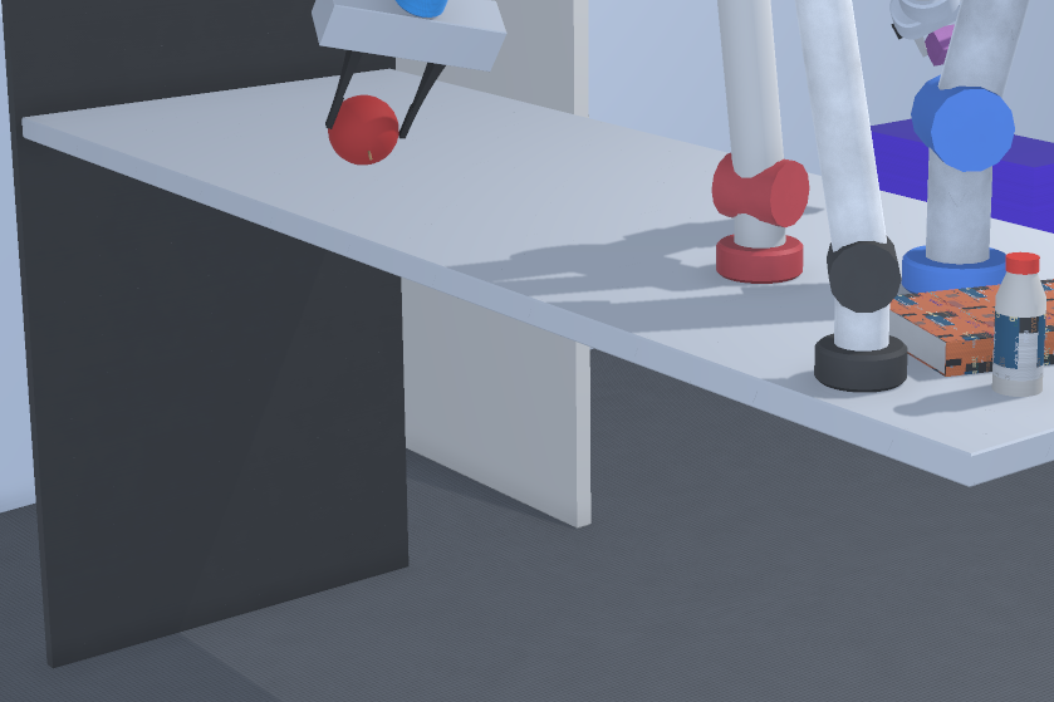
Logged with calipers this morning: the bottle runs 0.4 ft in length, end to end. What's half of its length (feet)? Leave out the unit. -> 0.2
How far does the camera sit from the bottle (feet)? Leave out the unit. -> 6.4
